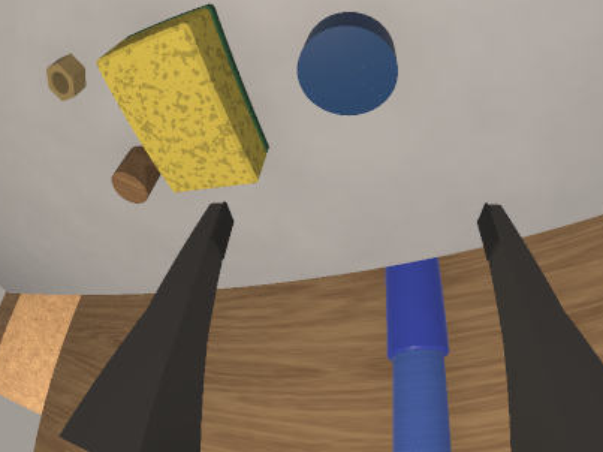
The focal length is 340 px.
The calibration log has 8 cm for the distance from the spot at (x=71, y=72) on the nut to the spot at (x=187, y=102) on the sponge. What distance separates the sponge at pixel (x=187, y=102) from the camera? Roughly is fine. 12 cm
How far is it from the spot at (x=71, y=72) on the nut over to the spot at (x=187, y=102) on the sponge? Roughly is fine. 8 cm
